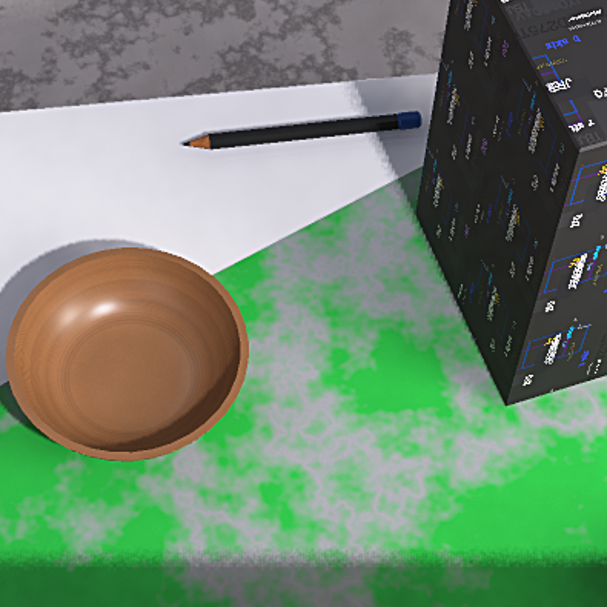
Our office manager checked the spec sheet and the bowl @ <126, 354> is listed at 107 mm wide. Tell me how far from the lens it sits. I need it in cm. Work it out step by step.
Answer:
Actual span: about 10.7 cm (your figure)
Endpoints: (6, 354), (248, 354)
Apparent span = 248 - 6 = 242 px
Focal length: about 1740 px
Distance from the camera = focal length * actual span / apparent span = 1740 * 10.7 / 242 = 76.9 cm
